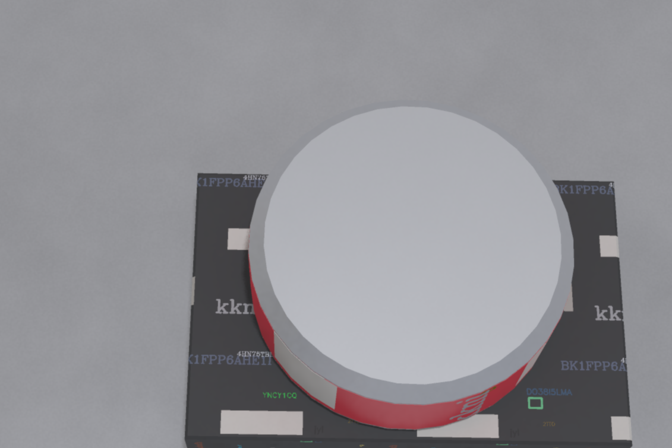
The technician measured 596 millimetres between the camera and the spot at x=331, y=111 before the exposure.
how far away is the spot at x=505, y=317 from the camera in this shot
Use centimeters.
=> 46.9 centimetres
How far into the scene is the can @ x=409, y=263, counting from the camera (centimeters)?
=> 47.5 centimetres
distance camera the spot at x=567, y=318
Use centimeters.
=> 51.8 centimetres
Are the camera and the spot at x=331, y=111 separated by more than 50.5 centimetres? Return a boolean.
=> True
